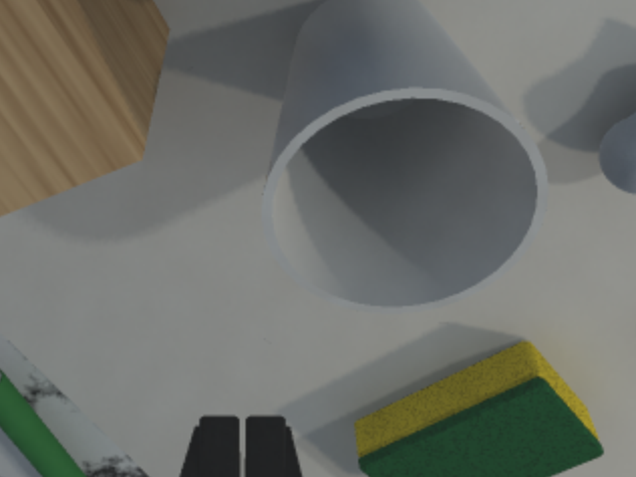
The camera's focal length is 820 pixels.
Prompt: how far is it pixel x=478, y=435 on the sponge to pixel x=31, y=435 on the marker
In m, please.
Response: 0.22 metres

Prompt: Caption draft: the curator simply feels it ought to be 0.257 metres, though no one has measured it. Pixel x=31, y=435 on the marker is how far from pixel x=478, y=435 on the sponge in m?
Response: 0.22 metres

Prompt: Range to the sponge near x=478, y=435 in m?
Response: 0.406 metres

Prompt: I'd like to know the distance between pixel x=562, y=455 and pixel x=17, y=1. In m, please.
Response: 0.337 metres

